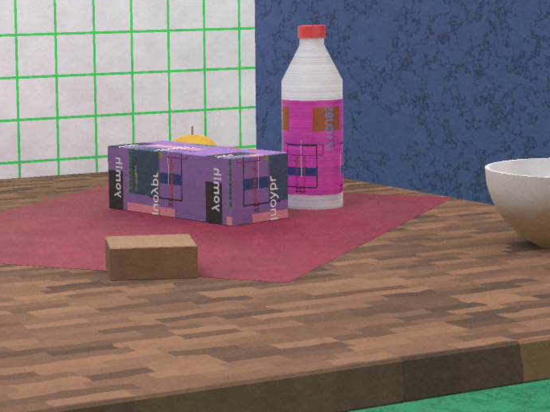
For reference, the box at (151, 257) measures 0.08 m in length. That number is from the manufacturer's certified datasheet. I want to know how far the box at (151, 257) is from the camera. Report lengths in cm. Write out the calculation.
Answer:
True size ≈ 8.0 cm (given)
Opposite edges: (105, 258), (197, 255)
Size in the image = sqrt((197 - 105)^2 + (258 - 255)^2) = 92 px
Focal length ≈ 1560 px
Depth = focal length * true size / size in the image = 1560 * 8.0 / 92 = 135.7 cm
